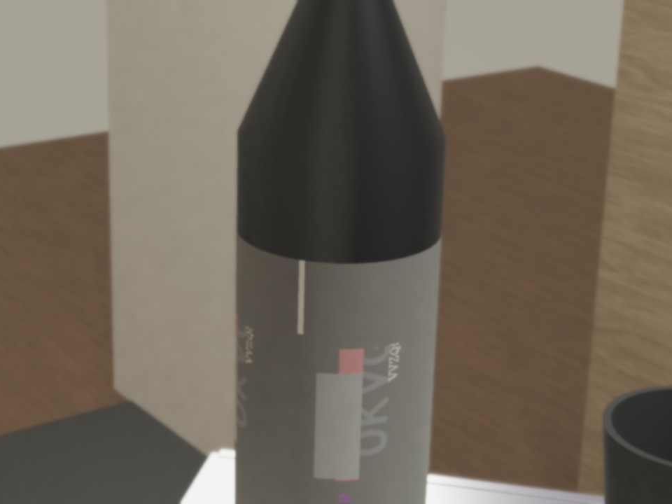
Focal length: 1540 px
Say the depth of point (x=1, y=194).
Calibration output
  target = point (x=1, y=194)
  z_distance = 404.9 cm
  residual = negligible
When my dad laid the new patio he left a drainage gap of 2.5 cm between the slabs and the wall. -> It's 404.9 cm.
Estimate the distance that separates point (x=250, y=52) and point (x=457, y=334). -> 109.8 cm
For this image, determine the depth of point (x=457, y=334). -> The camera is 325.3 cm from point (x=457, y=334).
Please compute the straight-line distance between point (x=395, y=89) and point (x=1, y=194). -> Straight line: 372.3 cm.
